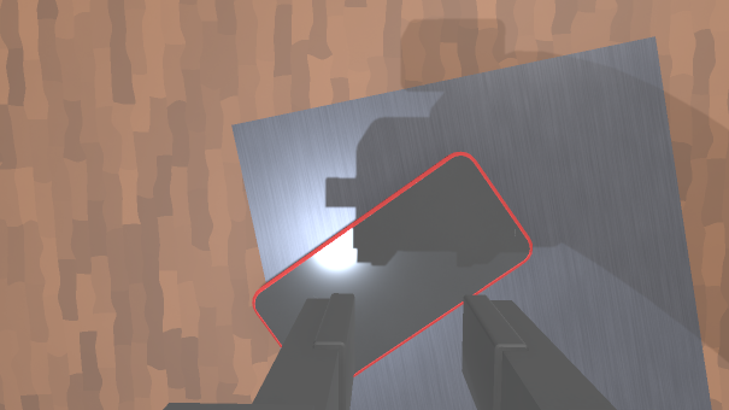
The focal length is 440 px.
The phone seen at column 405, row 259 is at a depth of 23.4 cm.
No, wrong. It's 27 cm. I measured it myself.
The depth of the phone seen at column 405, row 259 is 27 cm.
